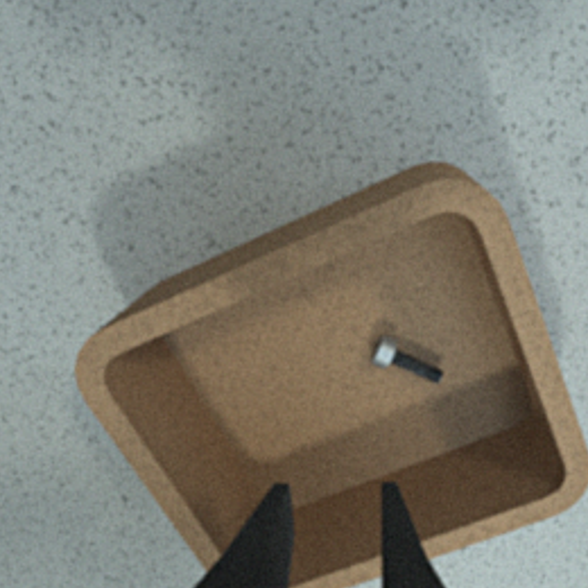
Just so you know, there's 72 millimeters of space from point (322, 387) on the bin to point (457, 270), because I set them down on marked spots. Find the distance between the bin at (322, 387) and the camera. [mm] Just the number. 253
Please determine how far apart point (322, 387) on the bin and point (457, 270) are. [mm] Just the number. 72
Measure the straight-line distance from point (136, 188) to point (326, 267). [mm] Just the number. 73
